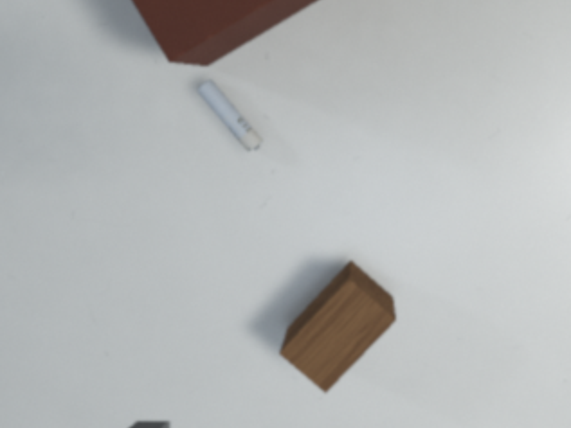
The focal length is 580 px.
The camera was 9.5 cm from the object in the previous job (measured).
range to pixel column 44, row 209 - 35.1 cm.
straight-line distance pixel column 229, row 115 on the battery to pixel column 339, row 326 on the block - 12.7 cm.
